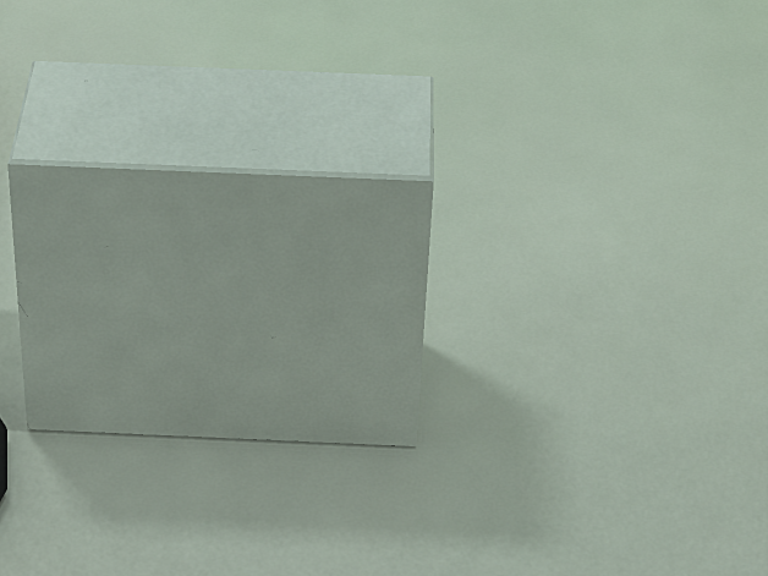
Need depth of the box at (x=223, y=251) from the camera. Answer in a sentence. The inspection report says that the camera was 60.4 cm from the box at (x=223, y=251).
You said it's 60.4 cm.
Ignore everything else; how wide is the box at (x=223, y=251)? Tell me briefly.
10.6 cm
